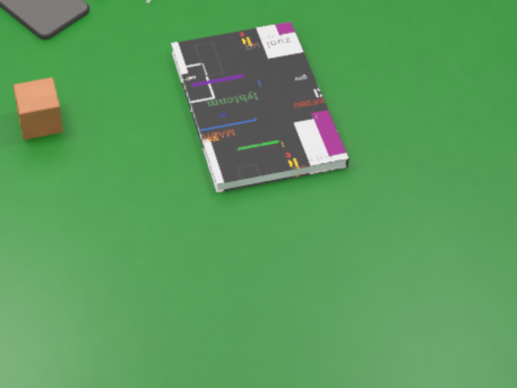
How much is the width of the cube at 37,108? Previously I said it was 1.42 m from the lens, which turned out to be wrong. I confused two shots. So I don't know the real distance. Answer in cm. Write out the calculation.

Depth ≈ 127.6 cm
Edge pixels: (18, 112), (58, 104)
Apparent size = sqrt((58 - 18)^2 + (112 - 104)^2) = 41 px
Focal length ≈ 1250 px
Physical size = depth * apparent size / focal length = 127.6 * 41 / 1250 = 4.2 cm
